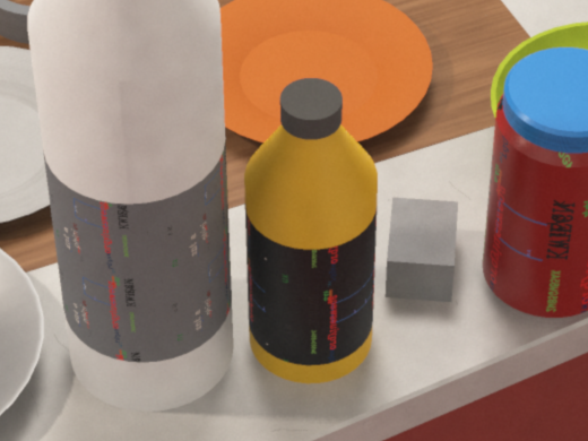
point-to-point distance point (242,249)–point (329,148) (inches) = 7
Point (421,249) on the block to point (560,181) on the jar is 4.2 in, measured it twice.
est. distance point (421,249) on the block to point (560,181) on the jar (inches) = 4.2
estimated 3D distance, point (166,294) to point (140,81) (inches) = 5.5
